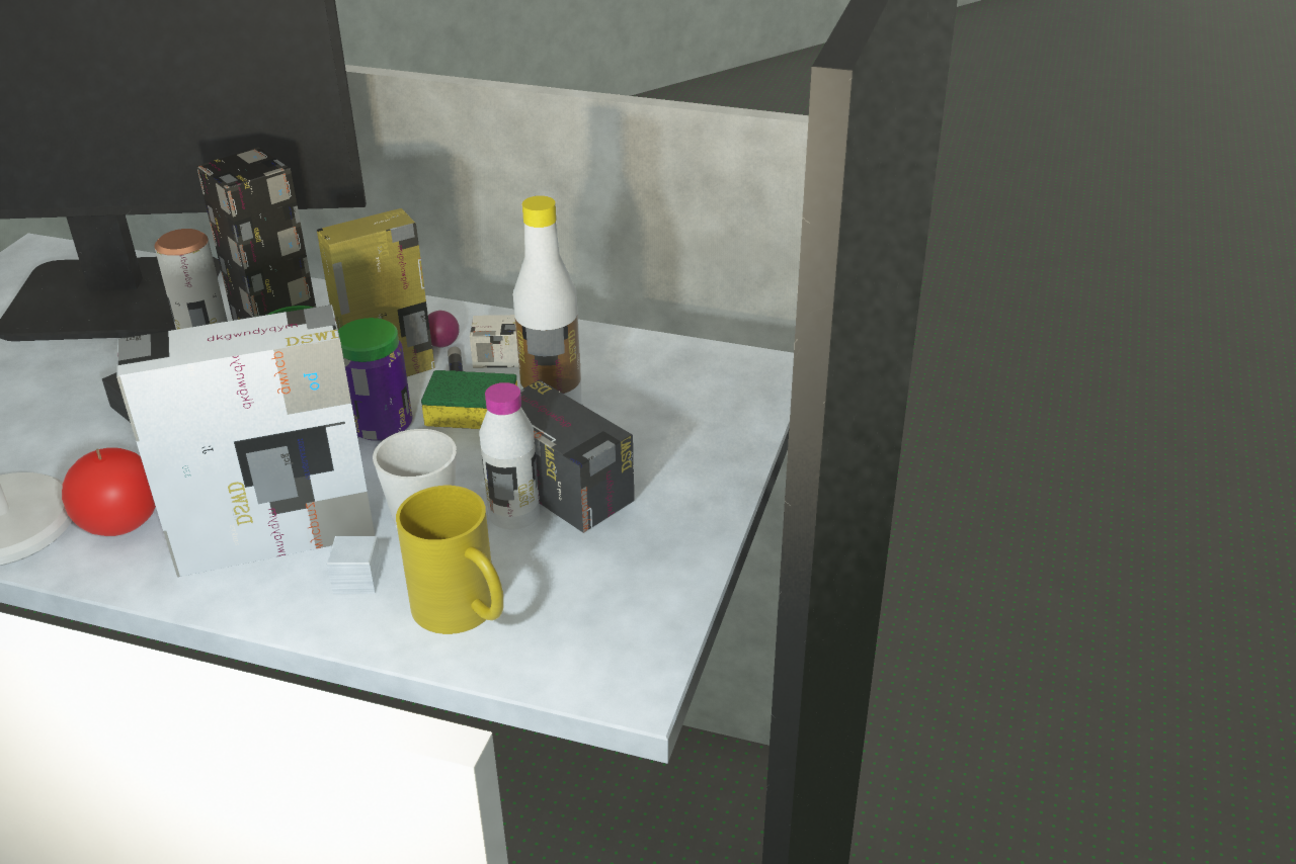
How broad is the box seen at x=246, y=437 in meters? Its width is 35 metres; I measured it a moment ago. 35 metres can't be right. It looks like about 0.169 metres.
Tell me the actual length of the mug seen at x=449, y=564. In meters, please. About 0.12 metres
